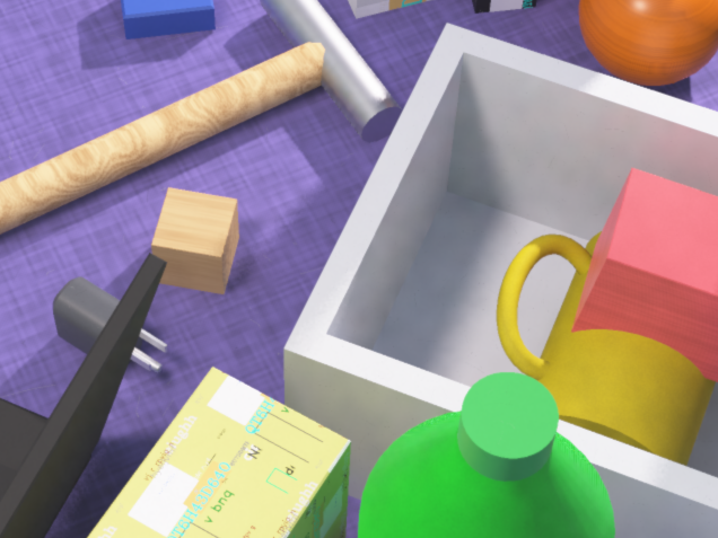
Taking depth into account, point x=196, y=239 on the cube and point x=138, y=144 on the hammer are 7.8 cm apart.
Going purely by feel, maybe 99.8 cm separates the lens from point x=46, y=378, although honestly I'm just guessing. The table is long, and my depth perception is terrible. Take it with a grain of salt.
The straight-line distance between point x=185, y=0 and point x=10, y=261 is 18.4 cm.
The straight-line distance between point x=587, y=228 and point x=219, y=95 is 21 cm.
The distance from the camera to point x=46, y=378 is 90.9 cm.
